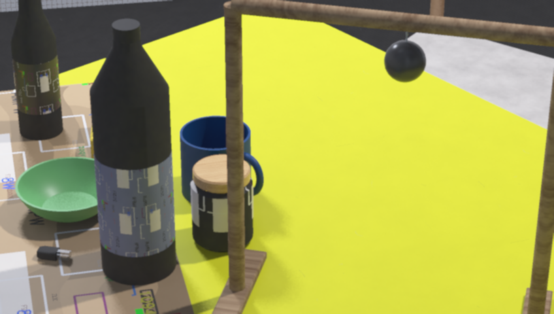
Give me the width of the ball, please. 0.04 metres
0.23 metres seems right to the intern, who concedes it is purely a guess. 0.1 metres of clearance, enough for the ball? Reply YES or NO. YES
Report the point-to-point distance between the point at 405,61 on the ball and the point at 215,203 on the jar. 0.36 metres
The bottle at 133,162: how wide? 0.09 metres
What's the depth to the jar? 1.69 metres
